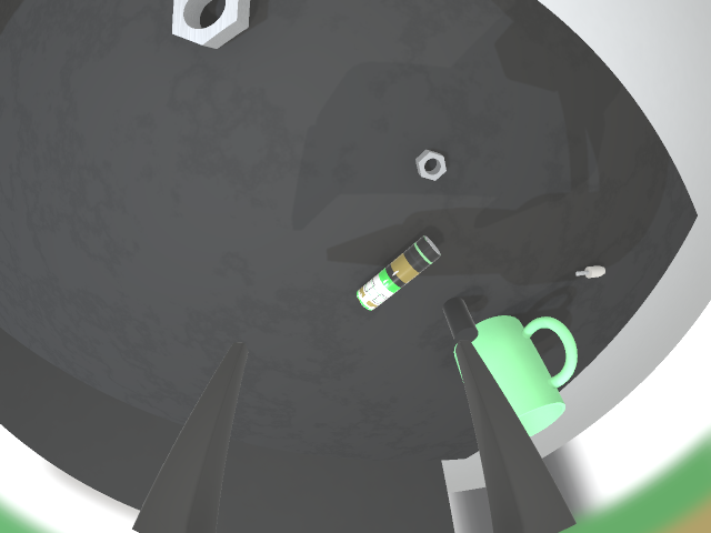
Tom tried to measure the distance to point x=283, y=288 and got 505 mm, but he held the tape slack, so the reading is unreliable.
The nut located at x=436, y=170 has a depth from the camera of 166 mm.
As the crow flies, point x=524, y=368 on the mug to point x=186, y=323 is 300 mm.
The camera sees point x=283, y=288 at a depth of 217 mm.
